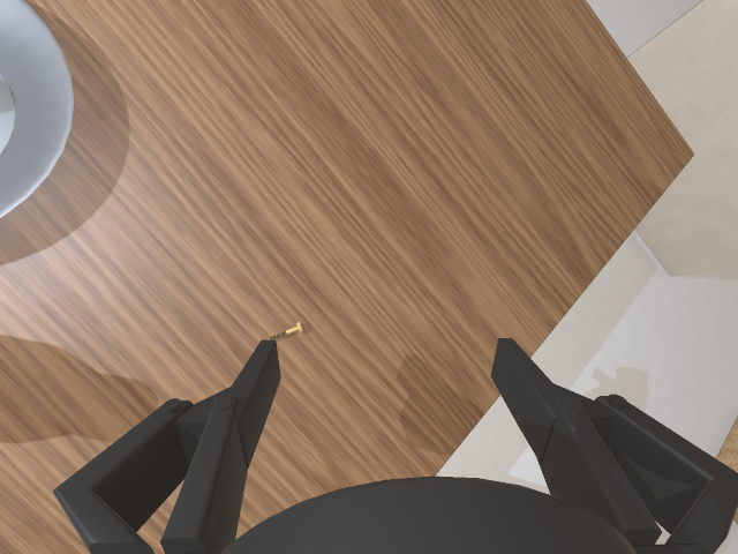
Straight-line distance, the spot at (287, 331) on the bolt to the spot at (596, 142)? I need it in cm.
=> They're about 34cm apart.
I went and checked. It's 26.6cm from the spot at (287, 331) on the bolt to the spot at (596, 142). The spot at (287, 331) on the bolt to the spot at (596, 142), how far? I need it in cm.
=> Straight line: 26.6cm.
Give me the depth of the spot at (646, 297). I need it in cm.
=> The camera is 94.3cm from the spot at (646, 297).
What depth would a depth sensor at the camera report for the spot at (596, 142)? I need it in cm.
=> 23.8cm.
